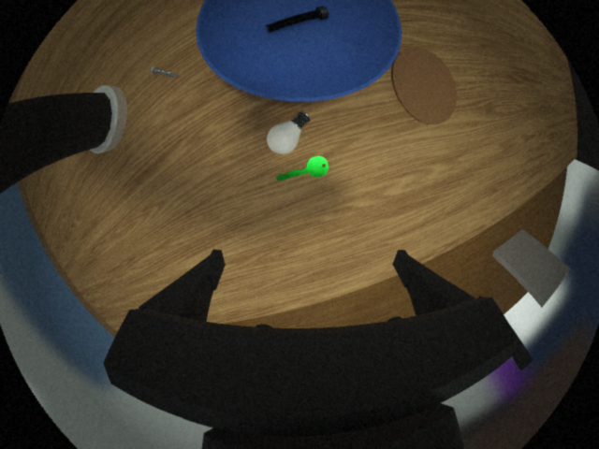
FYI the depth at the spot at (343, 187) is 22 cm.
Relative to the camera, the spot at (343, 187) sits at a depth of 22 cm.
